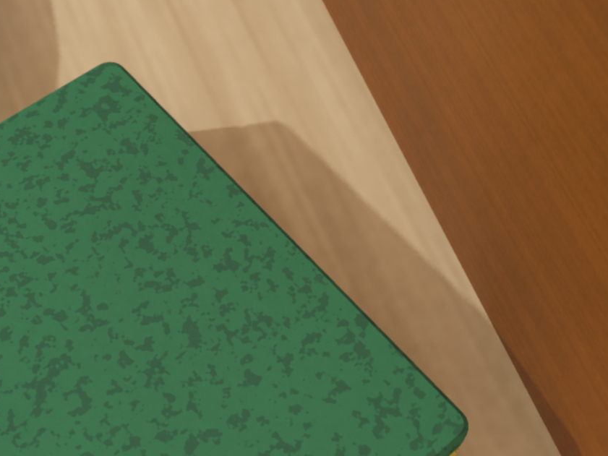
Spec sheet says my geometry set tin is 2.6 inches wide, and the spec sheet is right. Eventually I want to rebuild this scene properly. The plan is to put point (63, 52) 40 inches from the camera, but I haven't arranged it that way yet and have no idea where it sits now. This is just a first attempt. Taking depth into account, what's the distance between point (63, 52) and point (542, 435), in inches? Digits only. 5.5
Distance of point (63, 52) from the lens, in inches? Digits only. 9.6
